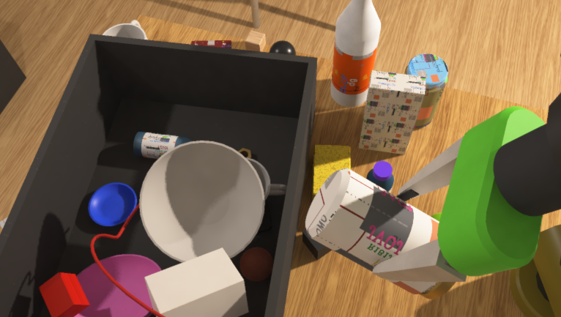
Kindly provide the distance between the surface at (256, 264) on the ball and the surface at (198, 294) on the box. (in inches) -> roughly 6.4 inches
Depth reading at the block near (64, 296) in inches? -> roughly 30.2 inches
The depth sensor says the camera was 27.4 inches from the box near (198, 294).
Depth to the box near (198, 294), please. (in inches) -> 27.4 inches
